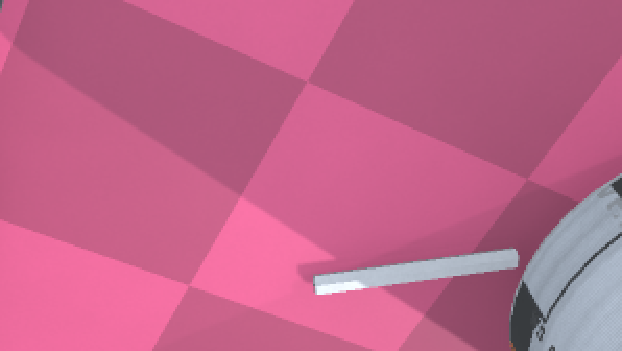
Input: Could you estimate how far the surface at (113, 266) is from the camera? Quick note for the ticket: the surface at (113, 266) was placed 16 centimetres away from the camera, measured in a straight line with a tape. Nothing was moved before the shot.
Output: 16 centimetres
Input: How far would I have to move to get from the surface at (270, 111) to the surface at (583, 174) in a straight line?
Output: 5.6 centimetres
